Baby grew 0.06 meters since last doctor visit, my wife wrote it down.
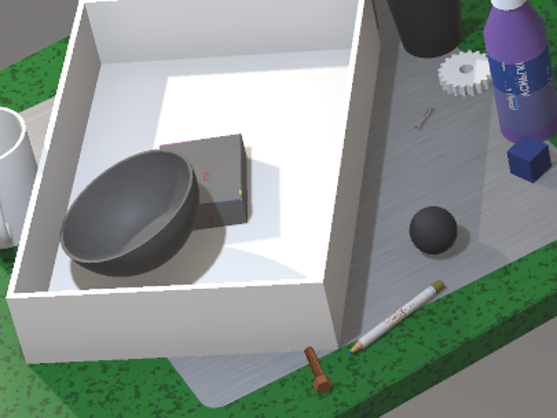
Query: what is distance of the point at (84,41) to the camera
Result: 3.01 meters
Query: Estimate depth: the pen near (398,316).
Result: 2.75 meters
